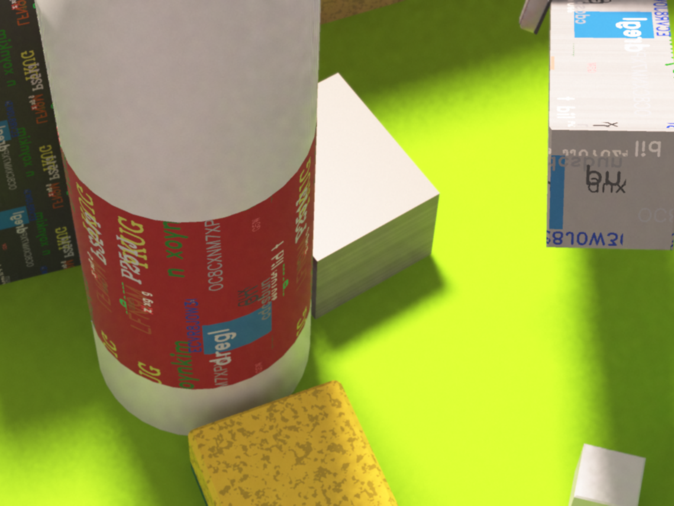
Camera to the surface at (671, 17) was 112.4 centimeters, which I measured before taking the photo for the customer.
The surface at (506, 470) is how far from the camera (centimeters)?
Approx. 94.9 centimetres.
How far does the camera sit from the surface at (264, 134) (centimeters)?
Approx. 74.3 centimetres.
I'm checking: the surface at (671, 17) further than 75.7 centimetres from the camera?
Yes.
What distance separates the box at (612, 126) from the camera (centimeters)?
Approx. 76.2 centimetres.
